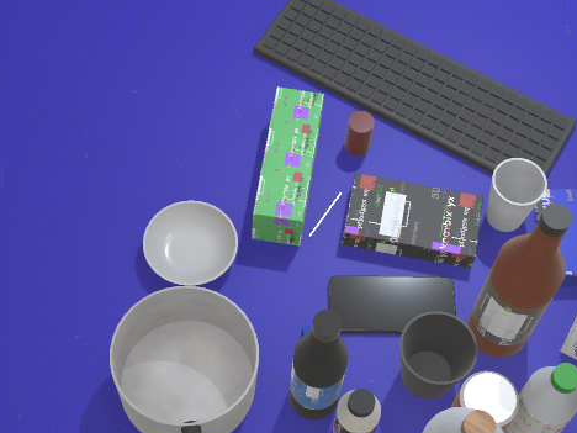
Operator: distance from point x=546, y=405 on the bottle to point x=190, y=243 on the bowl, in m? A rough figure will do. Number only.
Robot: 0.5
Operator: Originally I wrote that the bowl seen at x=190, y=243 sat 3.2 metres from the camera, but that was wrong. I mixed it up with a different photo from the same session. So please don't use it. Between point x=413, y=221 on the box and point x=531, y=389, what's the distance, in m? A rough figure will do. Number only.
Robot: 0.3
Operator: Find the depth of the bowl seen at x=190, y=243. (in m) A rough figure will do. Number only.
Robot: 1.5
